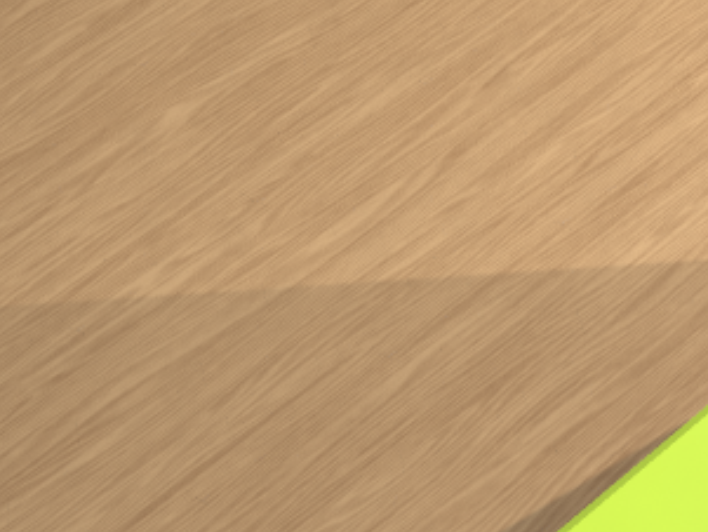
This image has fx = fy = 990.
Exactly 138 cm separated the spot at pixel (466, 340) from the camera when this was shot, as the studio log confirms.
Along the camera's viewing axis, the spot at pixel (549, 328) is 137 cm out.
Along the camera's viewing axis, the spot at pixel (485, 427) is 132 cm out.
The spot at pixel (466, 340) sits 138 cm from the camera.
